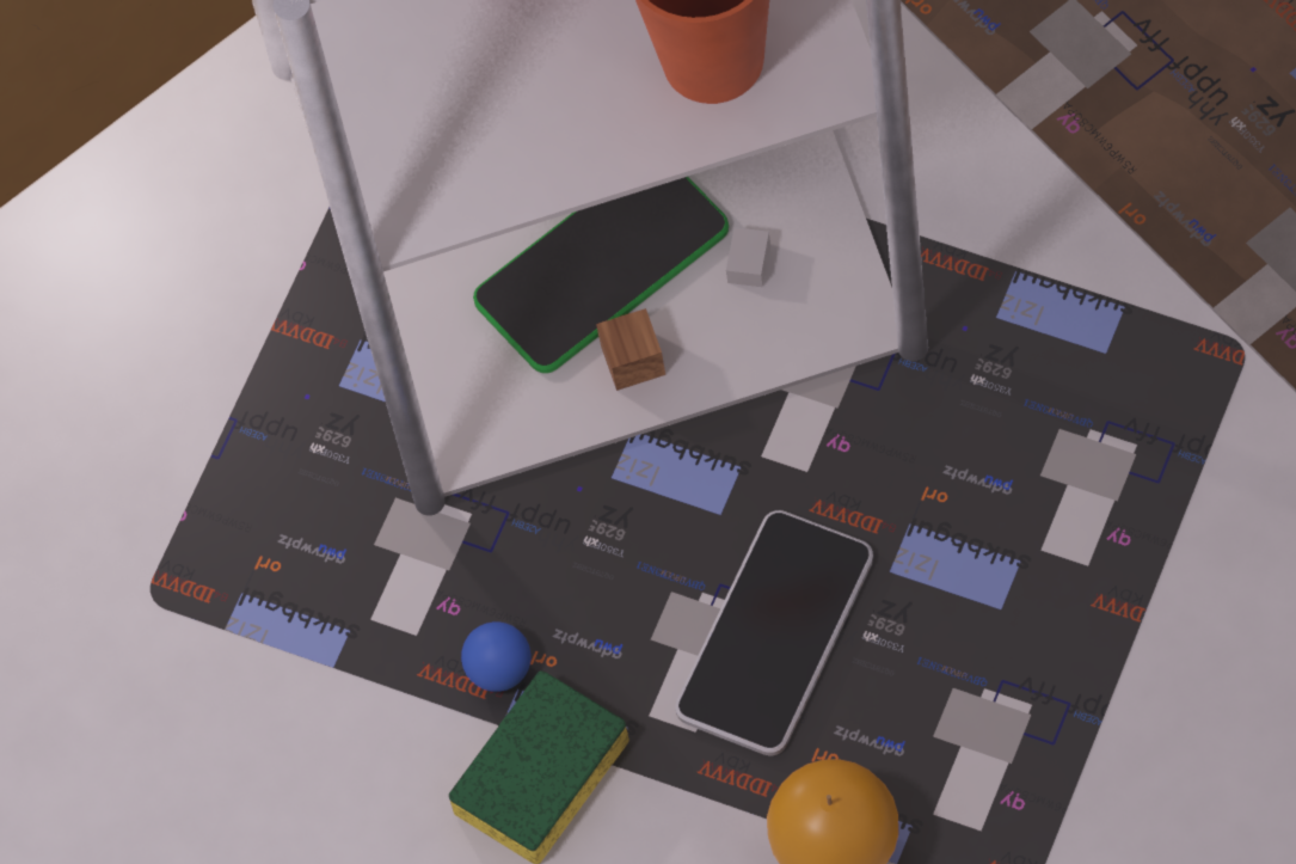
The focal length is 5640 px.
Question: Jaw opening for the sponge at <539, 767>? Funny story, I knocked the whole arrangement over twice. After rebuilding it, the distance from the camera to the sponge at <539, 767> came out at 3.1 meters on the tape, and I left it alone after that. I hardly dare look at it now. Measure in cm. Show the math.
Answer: Depth ≈ 310.0 cm (as stated)
Edge pixels: (493, 734), (585, 801)
Size in the image = √((585 - 493)² + (801 - 734)²) = 114 px
Real size = depth × size in the image / focal length = 310.0 × 114 / 5640 = 6.3 cm
